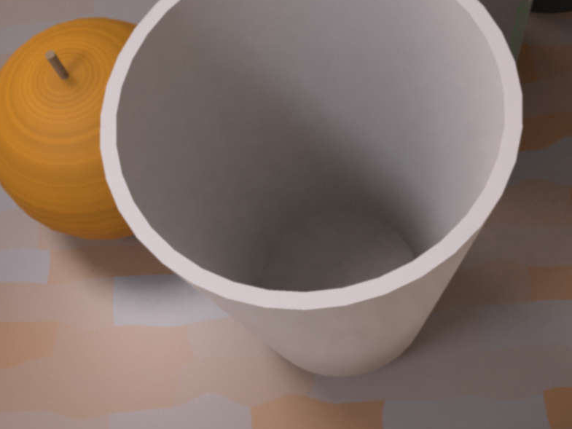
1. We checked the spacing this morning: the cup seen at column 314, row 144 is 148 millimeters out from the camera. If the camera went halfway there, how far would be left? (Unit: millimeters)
74 millimeters
